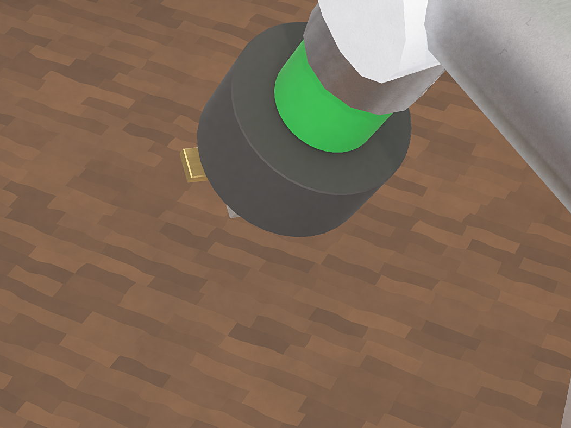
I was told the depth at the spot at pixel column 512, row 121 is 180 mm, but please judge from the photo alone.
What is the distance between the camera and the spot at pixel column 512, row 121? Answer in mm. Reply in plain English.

Relative to the camera, the spot at pixel column 512, row 121 sits at a depth of 437 mm.

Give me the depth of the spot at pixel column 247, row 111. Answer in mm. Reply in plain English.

Relative to the camera, the spot at pixel column 247, row 111 sits at a depth of 598 mm.

